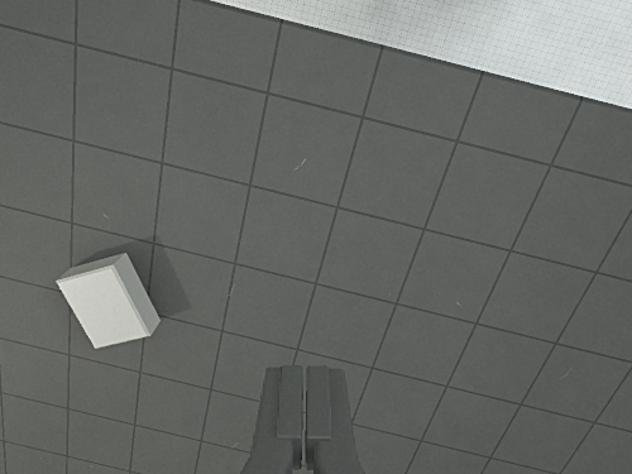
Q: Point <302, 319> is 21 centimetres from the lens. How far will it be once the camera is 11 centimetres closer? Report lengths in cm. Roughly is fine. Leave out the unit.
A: 10
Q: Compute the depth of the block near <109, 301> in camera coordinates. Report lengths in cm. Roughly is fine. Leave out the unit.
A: 20
